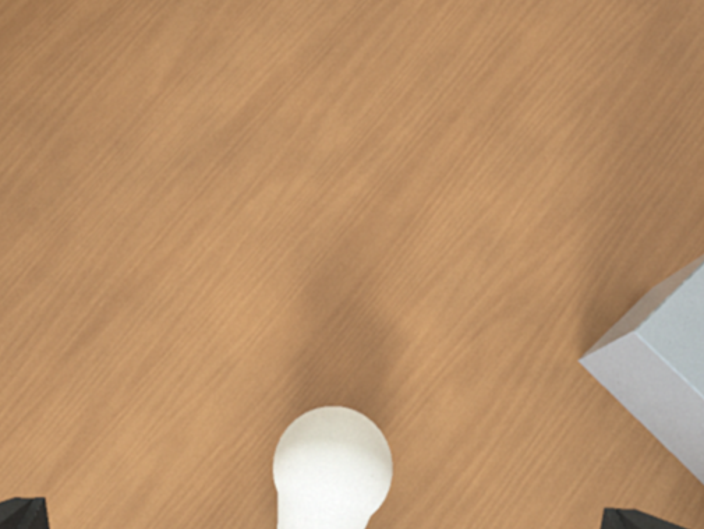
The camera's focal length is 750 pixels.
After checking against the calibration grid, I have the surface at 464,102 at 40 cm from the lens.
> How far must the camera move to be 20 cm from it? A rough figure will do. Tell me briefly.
Going by the figure you gave, it's 20 cm.
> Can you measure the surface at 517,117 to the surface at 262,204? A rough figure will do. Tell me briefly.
It comes to 14 cm.
